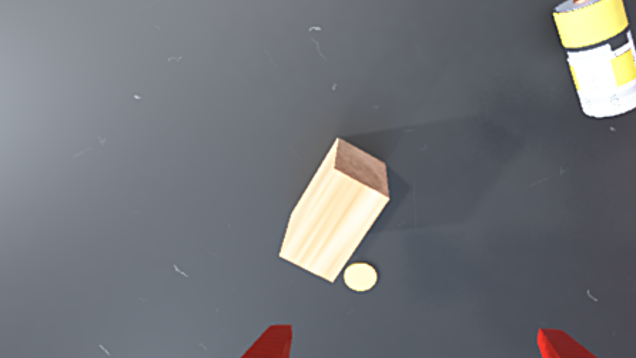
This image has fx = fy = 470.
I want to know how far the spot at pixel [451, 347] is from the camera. The spot at pixel [451, 347] is at a depth of 28.4 cm.
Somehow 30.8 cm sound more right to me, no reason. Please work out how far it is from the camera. Seen from the camera, the spot at pixel [451, 347] lies at a depth of 28.4 cm.
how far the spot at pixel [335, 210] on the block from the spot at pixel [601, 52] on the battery As the crow flies, the spot at pixel [335, 210] on the block to the spot at pixel [601, 52] on the battery is 13 cm.
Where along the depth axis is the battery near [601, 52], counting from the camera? The range from the camera to the battery near [601, 52] is 18.3 cm.
